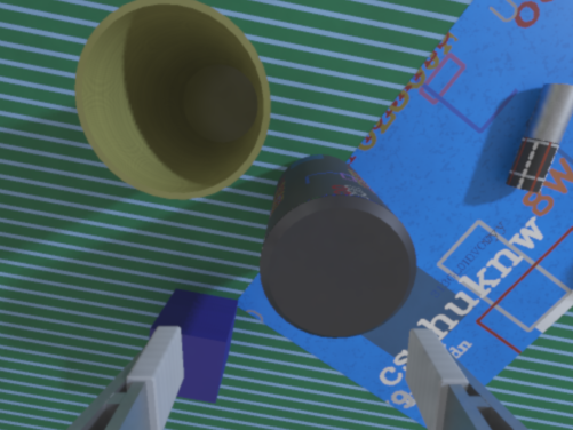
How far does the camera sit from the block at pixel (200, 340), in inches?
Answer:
9.4 in, roughly.
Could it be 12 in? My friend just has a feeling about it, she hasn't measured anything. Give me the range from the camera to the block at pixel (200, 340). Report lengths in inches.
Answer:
Maybe 9.4 in.
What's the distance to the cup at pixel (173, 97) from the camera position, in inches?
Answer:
Somewhere near 8.7 in.
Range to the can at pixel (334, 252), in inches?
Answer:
5.5 in.
